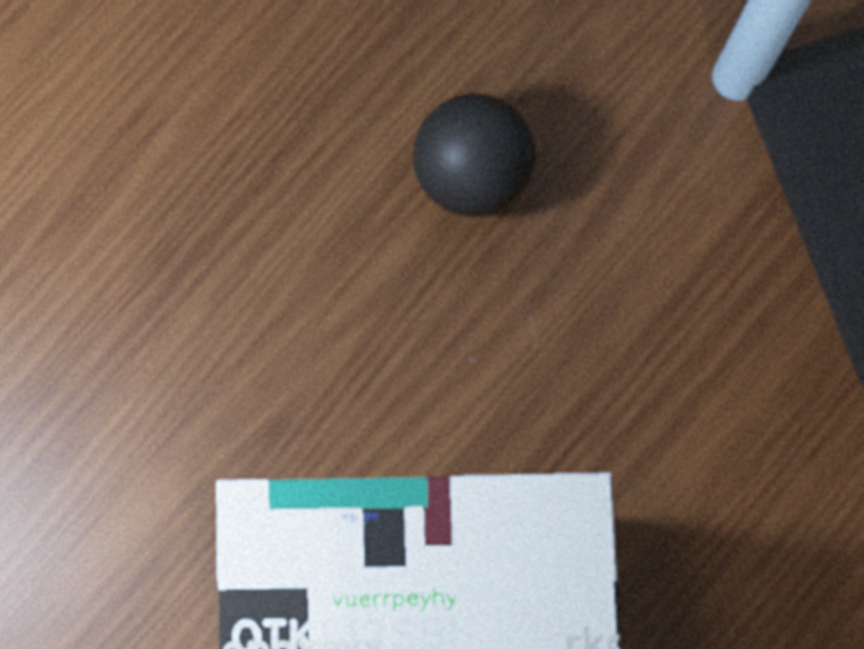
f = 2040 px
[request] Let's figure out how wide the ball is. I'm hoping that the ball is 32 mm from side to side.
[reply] 41 mm
